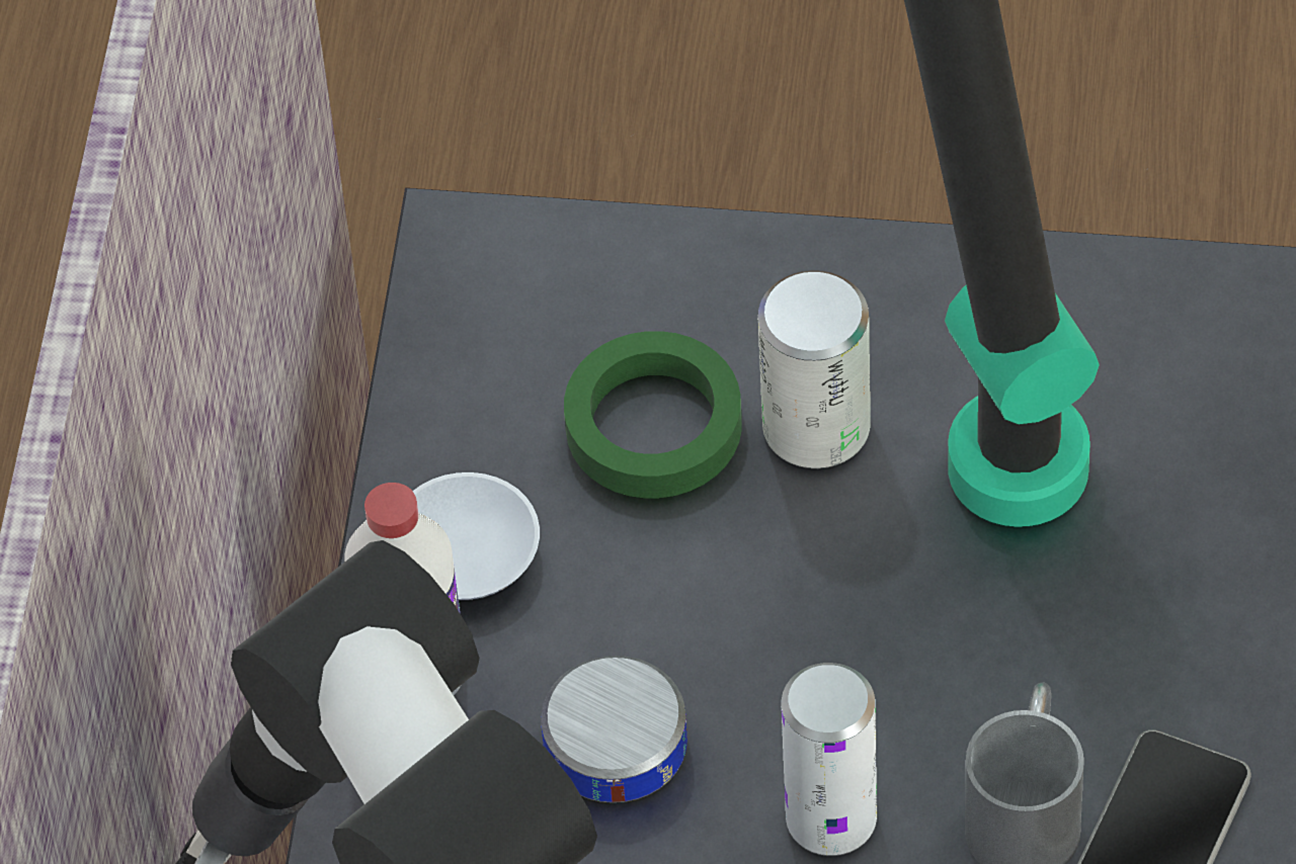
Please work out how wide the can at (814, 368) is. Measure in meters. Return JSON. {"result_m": 0.06}
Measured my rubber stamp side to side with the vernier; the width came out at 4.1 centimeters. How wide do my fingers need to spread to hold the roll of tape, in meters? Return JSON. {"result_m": 0.11}
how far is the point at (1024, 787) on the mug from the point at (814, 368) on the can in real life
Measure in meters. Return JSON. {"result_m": 0.28}
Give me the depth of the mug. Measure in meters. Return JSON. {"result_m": 3.14}
